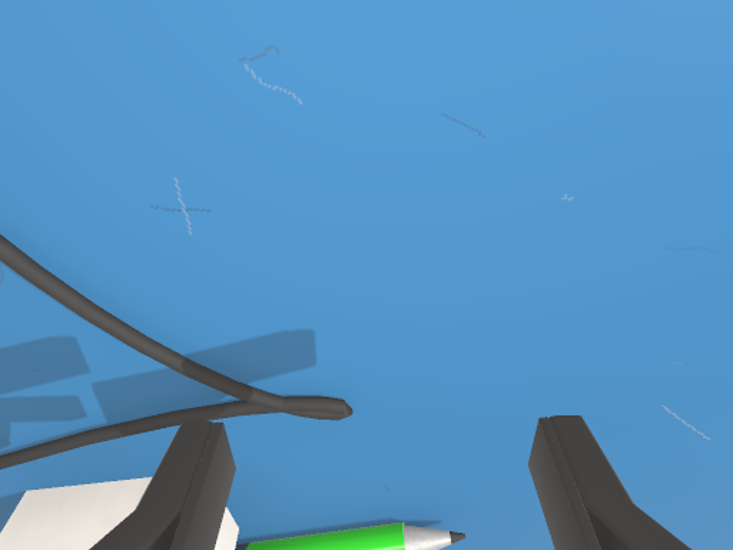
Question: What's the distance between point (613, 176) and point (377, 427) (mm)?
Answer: 120

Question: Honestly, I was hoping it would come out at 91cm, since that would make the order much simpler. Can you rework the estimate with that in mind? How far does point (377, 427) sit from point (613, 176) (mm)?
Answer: 120

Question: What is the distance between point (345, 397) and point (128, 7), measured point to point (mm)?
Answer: 133

